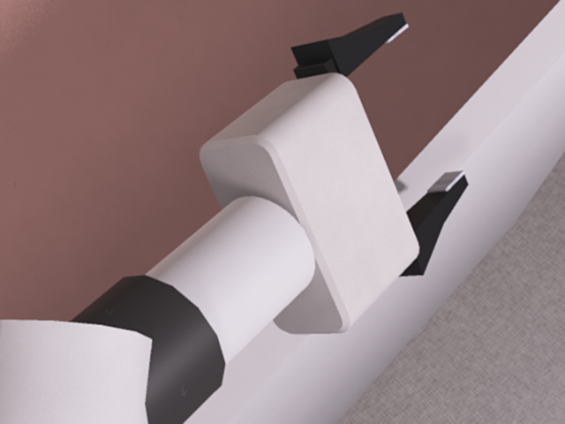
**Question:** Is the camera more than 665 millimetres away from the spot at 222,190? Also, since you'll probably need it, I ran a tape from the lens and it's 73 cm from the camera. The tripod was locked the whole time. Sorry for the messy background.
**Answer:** Yes

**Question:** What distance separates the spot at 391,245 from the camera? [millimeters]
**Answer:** 760 millimetres

